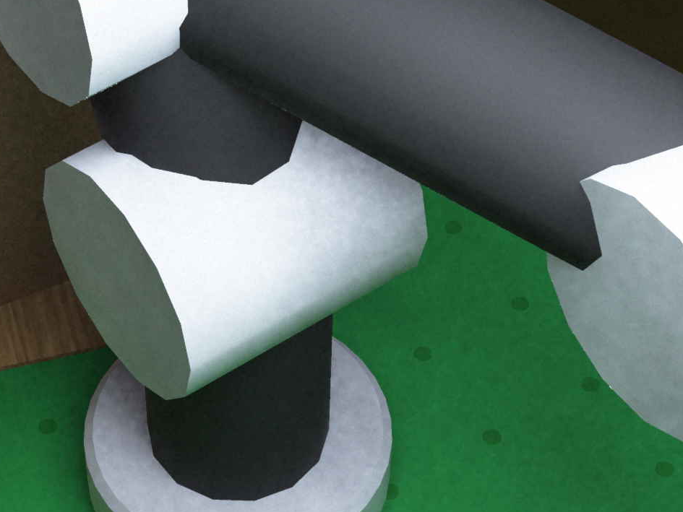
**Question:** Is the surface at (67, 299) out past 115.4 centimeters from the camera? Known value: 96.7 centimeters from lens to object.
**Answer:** no

